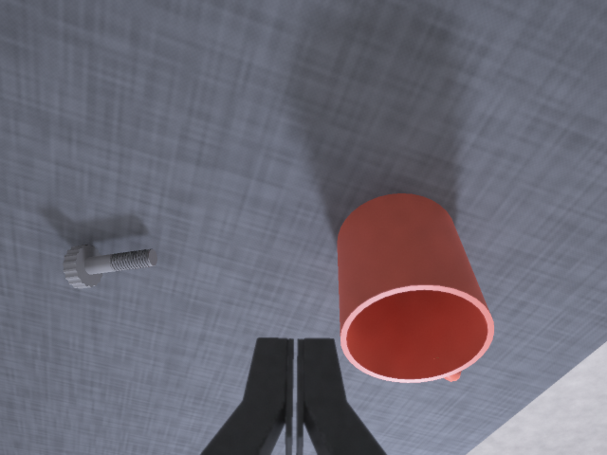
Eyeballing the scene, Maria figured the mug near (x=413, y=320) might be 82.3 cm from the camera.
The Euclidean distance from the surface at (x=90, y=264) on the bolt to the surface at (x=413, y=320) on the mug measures 21.2 cm.
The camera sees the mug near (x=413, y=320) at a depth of 26.9 cm.
